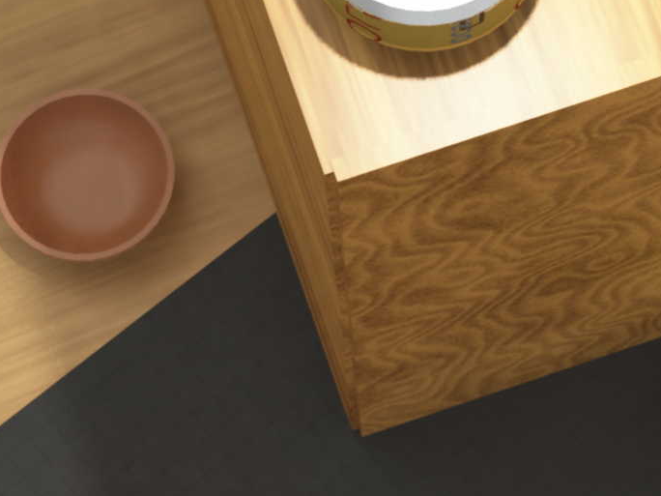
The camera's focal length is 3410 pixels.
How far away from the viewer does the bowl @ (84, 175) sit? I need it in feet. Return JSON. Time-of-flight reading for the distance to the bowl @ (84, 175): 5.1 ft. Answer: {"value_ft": 5.1}
